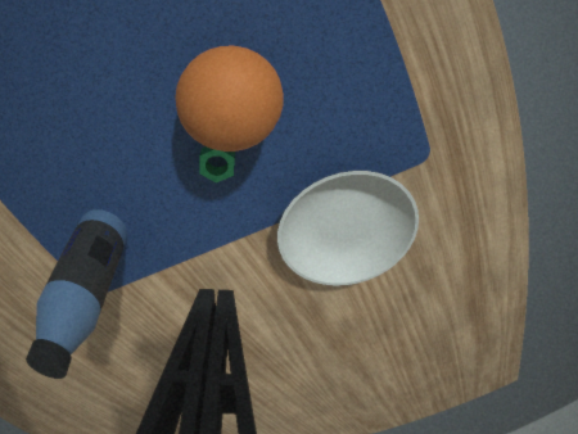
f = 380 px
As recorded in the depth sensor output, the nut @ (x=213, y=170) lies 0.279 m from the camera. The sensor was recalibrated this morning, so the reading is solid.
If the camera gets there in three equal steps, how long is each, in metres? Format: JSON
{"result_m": 0.093}

